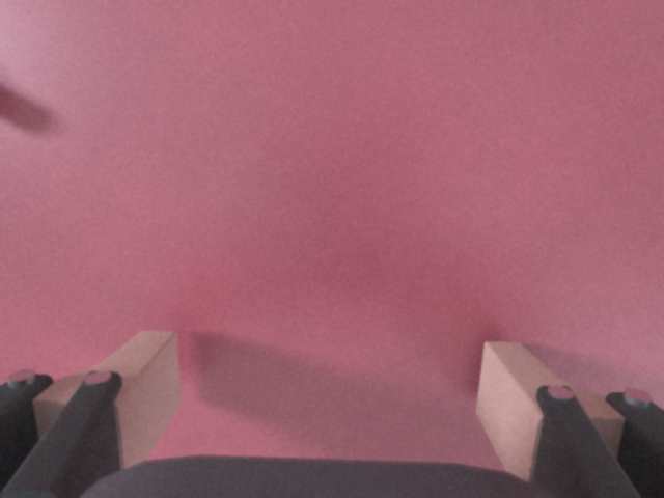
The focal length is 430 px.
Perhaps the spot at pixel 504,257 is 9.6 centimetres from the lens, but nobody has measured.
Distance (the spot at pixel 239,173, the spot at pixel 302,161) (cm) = 1.6
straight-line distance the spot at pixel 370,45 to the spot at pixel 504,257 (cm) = 6.1
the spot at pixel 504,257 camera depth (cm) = 11.1
